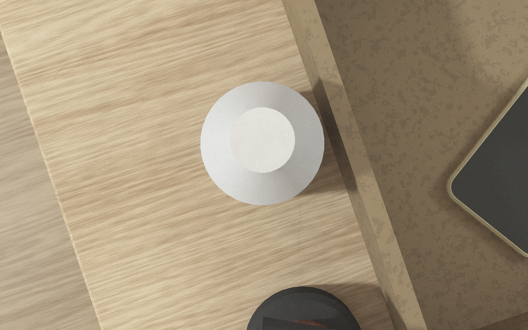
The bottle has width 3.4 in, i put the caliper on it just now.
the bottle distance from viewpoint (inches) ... 21.4
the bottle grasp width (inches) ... 3.4
